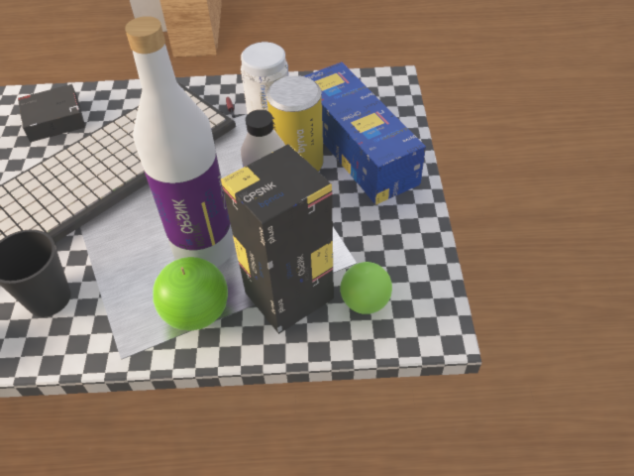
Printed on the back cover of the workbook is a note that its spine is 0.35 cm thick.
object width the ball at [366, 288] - 5.4 cm
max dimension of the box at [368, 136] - 21.2 cm
